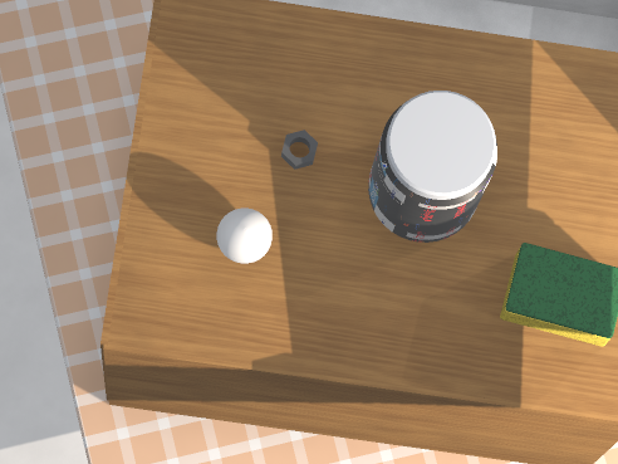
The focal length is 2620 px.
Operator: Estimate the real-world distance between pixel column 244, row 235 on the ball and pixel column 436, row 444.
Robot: As the crow flies, pixel column 244, row 235 on the ball to pixel column 436, row 444 is 1.1 feet.
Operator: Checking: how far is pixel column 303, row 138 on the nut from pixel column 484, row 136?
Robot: The vector from pixel column 303, row 138 on the nut to pixel column 484, row 136 has a length of 0.6 feet.
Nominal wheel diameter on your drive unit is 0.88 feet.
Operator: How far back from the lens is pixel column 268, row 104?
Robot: Measured from the camera, pixel column 268, row 104 is 6.8 feet away.
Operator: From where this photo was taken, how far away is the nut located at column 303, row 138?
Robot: Measured from the camera, the nut located at column 303, row 138 is 6.7 feet away.
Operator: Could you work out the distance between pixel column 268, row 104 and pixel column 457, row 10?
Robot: As the crow flies, pixel column 268, row 104 to pixel column 457, row 10 is 0.8 feet.
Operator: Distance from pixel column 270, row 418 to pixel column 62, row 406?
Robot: The 3D distance between pixel column 62, row 406 and pixel column 270, row 418 comes to 3.1 feet.
